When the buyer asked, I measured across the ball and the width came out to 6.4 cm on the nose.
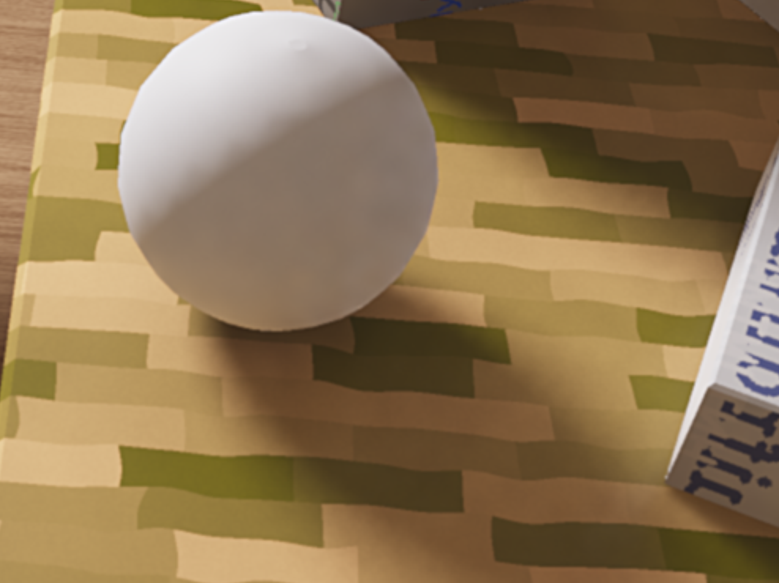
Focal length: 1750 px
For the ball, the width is 6.4 cm.
